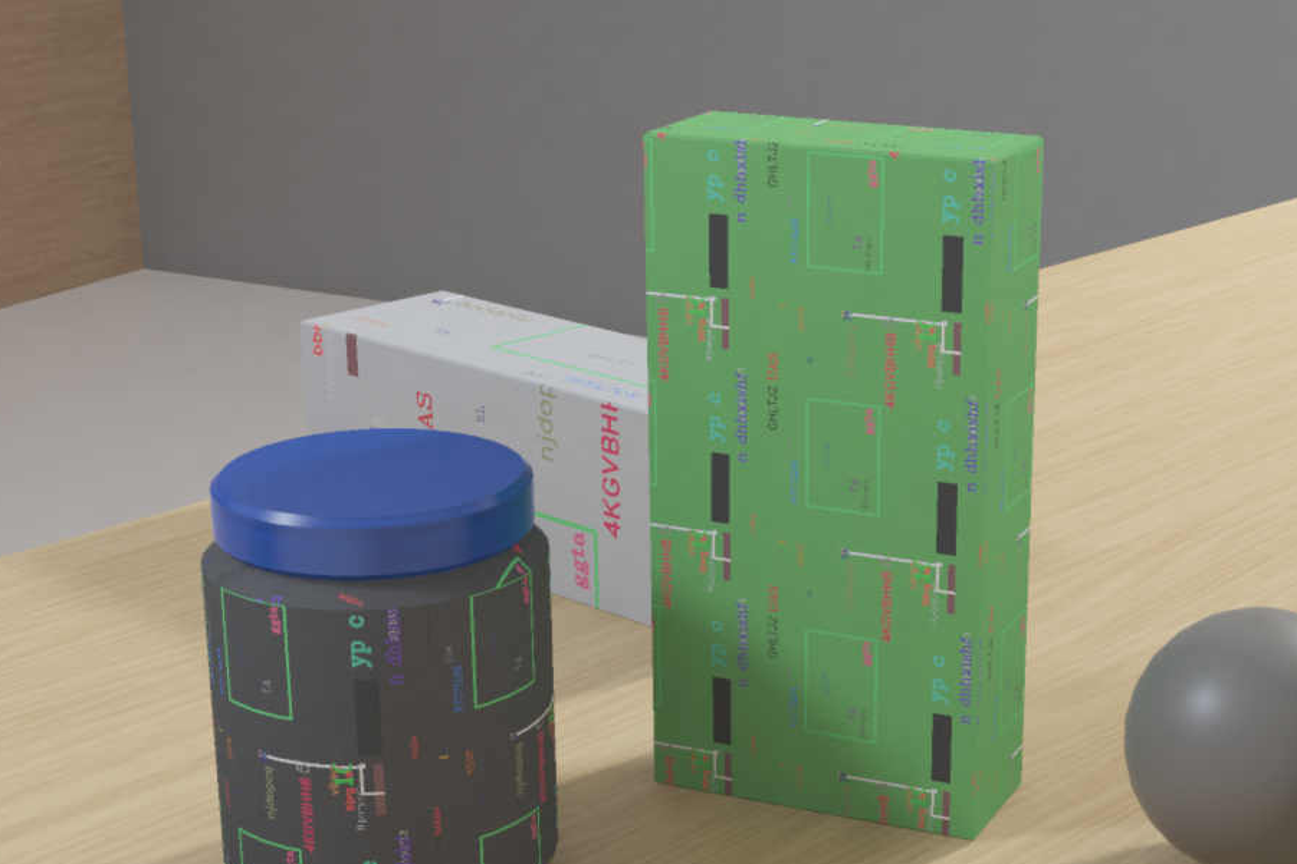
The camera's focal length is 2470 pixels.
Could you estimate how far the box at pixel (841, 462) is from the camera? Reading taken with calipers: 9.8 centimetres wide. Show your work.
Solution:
Physical span = 9.8 cm (as stated)
Opposite edges: (649, 469), (1031, 482)
Span in pixels = sqrt((1031 - 649)**2 + (482 - 469)**2) = 382 px
Depth = focal length * physical span / span in pixels = 2470 * 9.8 / 382 = 63.4 cm
